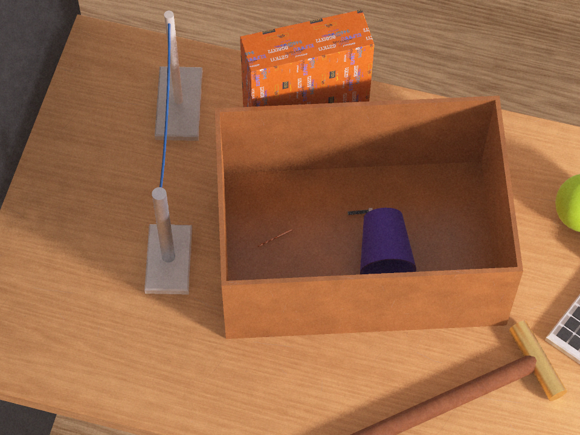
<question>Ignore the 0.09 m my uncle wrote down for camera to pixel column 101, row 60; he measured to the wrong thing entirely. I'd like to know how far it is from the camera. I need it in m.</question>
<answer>2.33 m, roughly.</answer>
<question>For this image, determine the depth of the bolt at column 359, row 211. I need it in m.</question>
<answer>Maybe 2.21 m.</answer>
